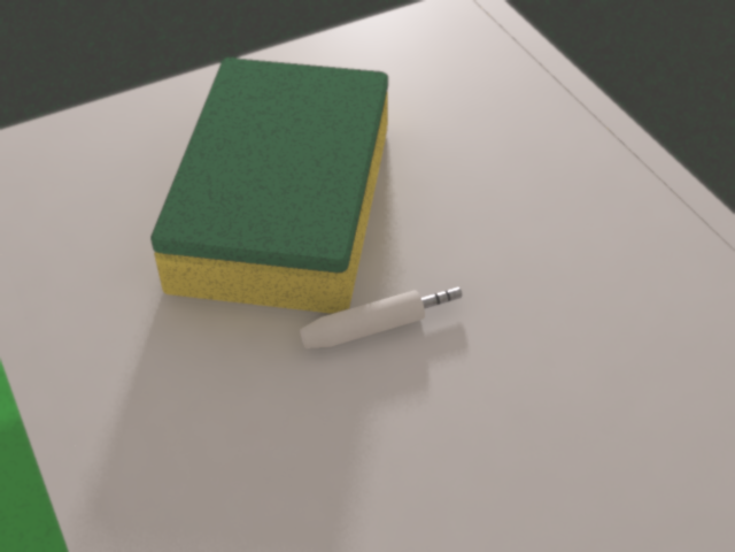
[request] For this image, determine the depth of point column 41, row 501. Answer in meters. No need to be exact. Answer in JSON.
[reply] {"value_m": 0.8}
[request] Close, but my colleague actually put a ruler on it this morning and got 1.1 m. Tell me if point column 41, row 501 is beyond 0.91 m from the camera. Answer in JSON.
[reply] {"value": true}
